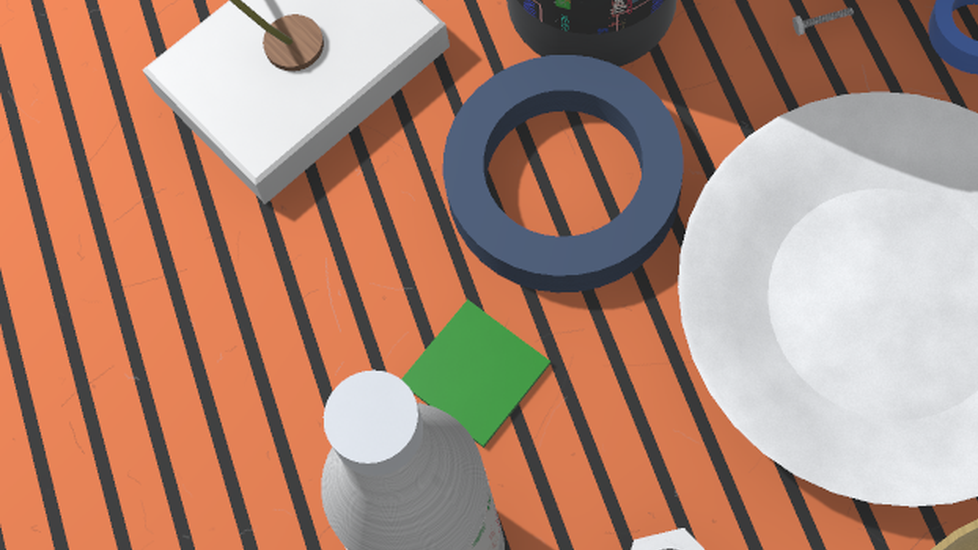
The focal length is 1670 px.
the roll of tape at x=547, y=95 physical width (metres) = 0.113
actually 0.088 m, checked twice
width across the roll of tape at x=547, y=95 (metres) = 0.088
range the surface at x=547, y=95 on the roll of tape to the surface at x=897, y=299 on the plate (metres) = 0.151
